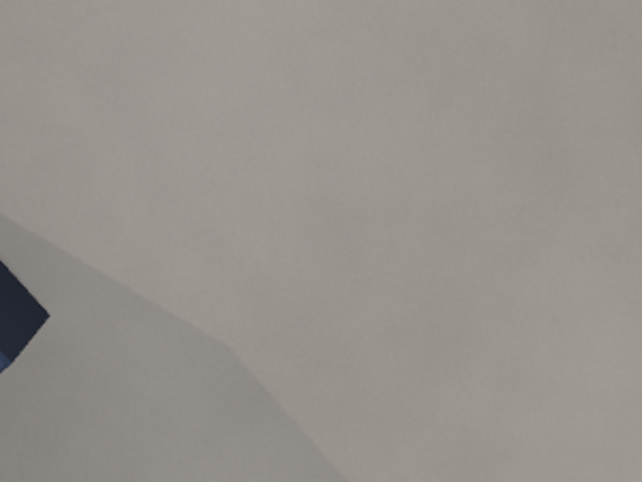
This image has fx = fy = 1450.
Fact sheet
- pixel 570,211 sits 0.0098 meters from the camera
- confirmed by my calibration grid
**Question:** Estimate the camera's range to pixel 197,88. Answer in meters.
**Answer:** About 0.305 meters.

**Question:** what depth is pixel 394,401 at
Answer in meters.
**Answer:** About 0.317 meters.

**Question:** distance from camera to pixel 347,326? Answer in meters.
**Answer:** About 0.314 meters.

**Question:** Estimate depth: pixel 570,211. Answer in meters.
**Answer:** 0.0098 meters can't be right. It looks like about 0.31 meters.

